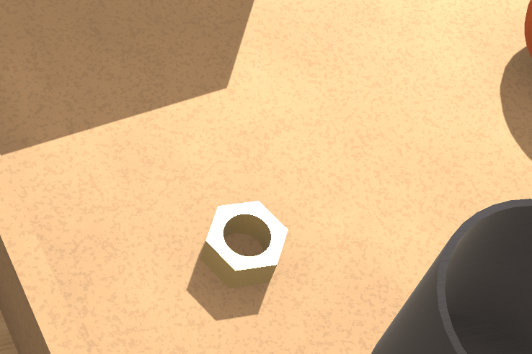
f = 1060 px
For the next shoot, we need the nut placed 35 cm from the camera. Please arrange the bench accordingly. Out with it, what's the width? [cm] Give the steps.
Distance ~ 45.1 cm
Opposite edges: (208, 232), (279, 256)
Size in pixels = sqrt((279 - 208)**2 + (256 - 232)**2) = 75 px
Real size = distance * size in pixels / focal length = 45.1 * 75 / 1060 = 3.2 cm
